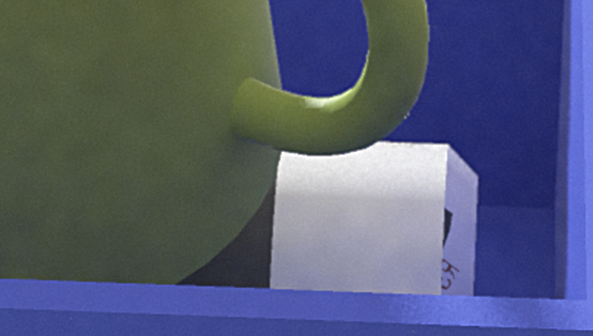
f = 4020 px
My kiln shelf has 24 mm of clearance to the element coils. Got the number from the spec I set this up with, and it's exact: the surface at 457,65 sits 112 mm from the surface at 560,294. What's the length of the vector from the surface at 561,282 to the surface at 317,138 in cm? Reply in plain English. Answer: Measured point to point, the surface at 561,282 and the surface at 317,138 are 15.6 cm apart.
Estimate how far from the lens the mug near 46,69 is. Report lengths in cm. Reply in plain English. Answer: The depth at the mug near 46,69 is 75 cm.
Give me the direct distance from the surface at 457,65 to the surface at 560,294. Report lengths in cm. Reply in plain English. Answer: The segment joining the surface at 457,65 and the surface at 560,294 has a length of 11.2 cm.
